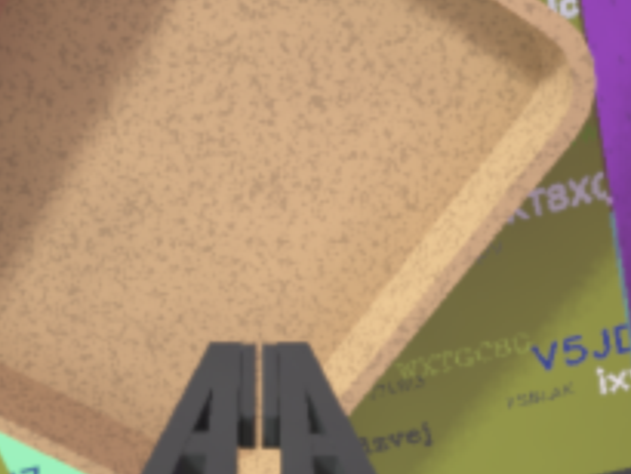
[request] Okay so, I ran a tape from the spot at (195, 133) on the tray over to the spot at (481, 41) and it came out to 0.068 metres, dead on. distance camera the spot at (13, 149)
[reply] ~0.171 metres
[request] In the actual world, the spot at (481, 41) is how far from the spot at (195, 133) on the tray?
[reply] 0.068 metres
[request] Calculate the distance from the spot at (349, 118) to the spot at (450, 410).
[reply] ~0.091 metres
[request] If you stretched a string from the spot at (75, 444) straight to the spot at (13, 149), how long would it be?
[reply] ~0.076 metres
